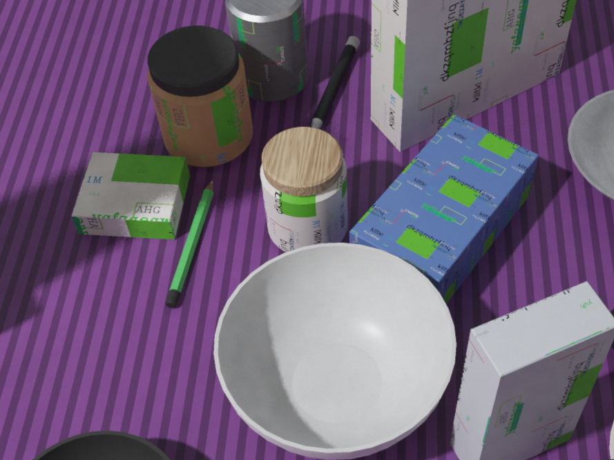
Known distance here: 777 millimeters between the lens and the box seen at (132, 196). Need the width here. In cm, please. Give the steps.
Distance from the camera ≈ 77.7 cm (from the question)
Endpoints: (79, 192), (183, 198)
Span in pixels = sqrt((183 - 79)^2 + (198 - 192)^2) = 104 px
Focal length ≈ 920 px
True span = distance from the camera * span in pixels / focal length = 77.7 * 104 / 920 = 8.8 cm
